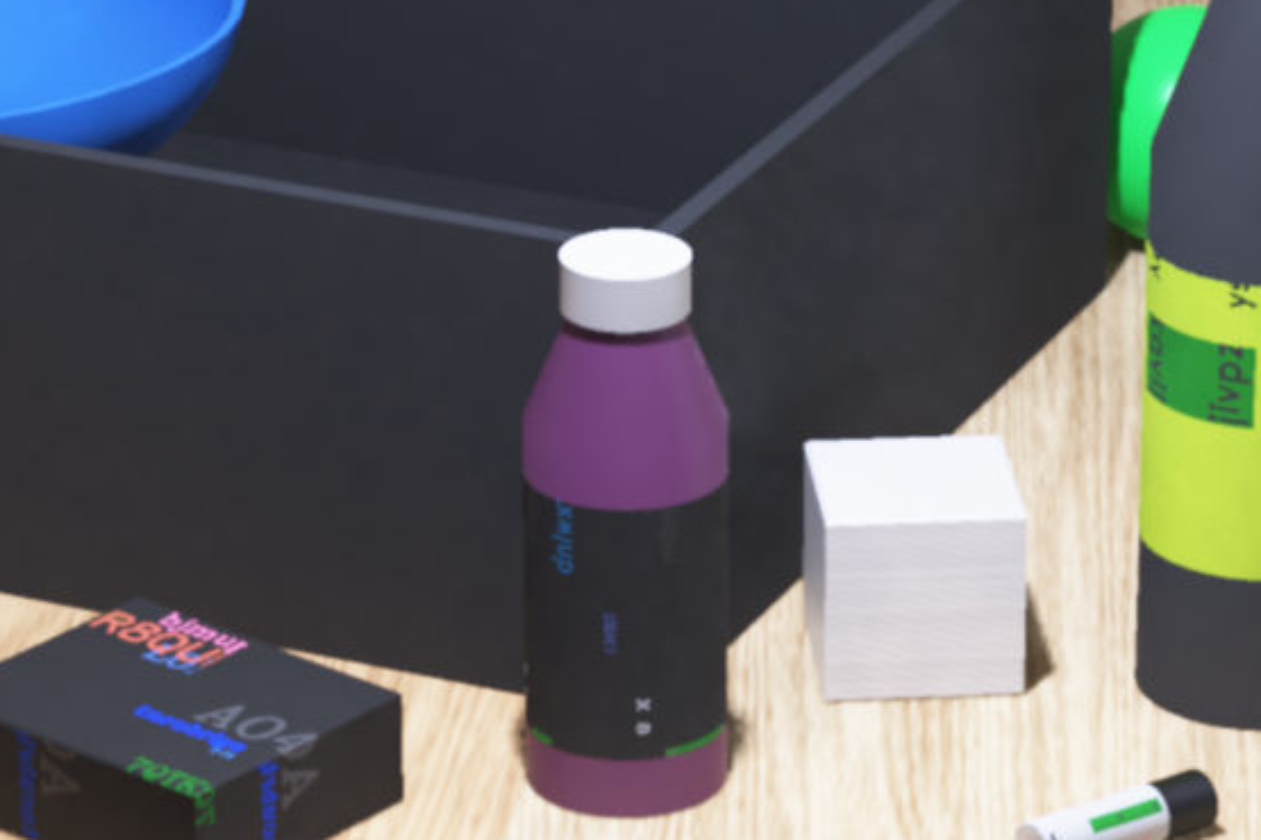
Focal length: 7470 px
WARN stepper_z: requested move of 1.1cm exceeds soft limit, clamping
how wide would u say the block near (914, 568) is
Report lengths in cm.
around 5cm
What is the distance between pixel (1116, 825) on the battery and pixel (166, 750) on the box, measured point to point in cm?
around 22cm
